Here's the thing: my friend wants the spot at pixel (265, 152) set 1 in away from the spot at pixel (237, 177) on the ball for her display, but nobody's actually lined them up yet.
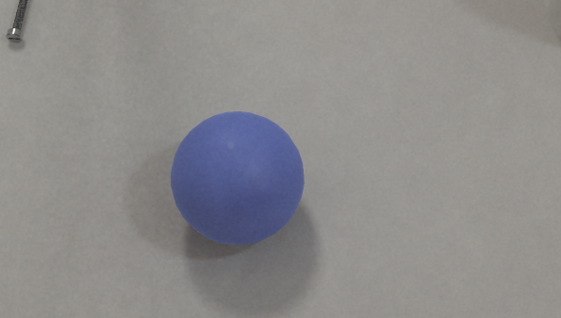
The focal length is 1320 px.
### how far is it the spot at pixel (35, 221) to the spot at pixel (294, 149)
5.8 in.

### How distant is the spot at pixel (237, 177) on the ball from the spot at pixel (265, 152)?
0.7 in.

